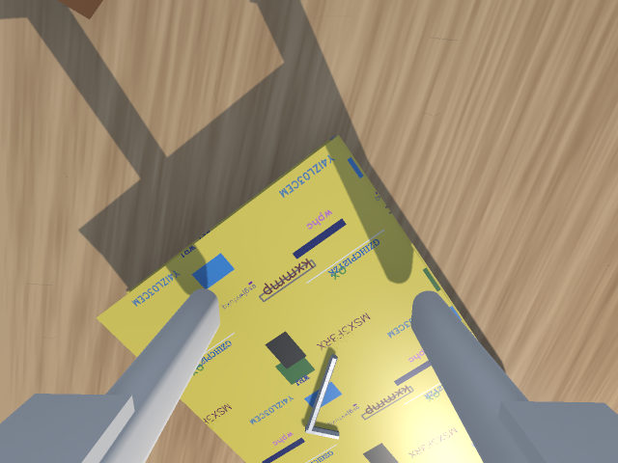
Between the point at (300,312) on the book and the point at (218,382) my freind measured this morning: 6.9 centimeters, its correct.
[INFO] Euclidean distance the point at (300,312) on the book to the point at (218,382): 6.9 centimeters
